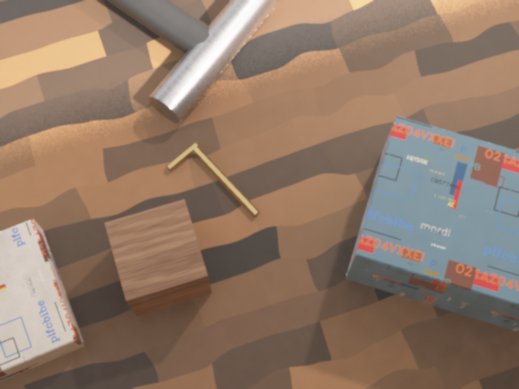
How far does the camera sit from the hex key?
59.2 cm.
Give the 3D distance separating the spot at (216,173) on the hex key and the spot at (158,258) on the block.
8.8 cm.
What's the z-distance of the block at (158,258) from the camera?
52.7 cm.
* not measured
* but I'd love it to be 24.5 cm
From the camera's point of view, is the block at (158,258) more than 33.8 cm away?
Yes.
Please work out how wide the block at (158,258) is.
5 cm.
